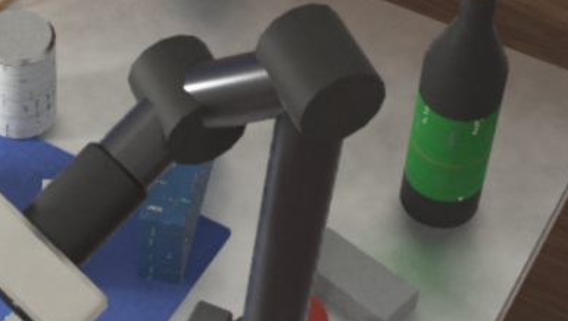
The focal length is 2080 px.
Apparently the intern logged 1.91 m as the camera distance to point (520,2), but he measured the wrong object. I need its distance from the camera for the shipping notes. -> ~2.27 m
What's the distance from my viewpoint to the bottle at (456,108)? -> ~1.85 m
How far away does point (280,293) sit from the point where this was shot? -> ~1.59 m
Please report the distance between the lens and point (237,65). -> ~1.47 m
